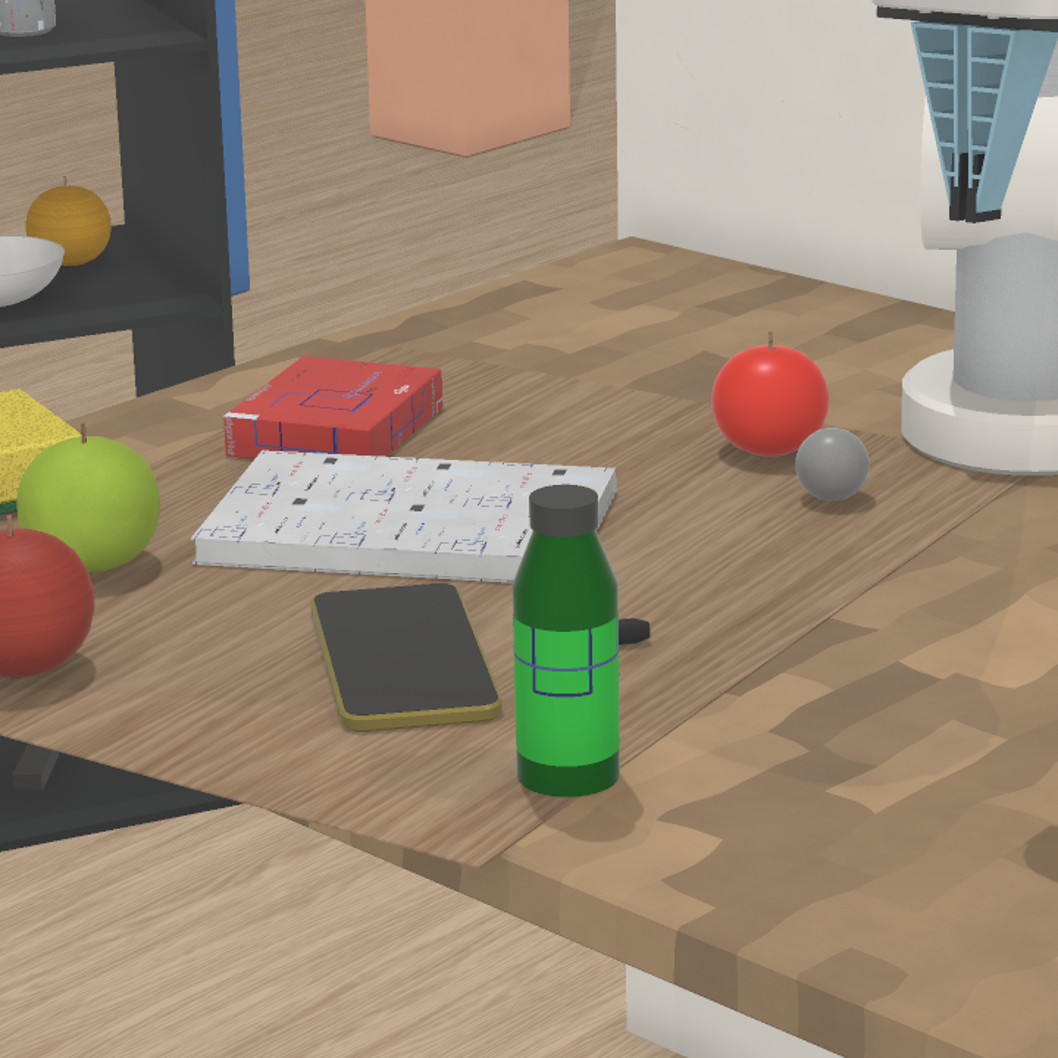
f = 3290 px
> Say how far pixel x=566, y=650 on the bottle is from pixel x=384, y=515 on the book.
~0.33 metres
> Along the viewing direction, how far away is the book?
~1.75 metres
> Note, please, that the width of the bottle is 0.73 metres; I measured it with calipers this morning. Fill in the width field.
I think there's been a mix-up: it looks like 0.05 metres, not 0.73 metres.
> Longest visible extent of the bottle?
~0.14 metres
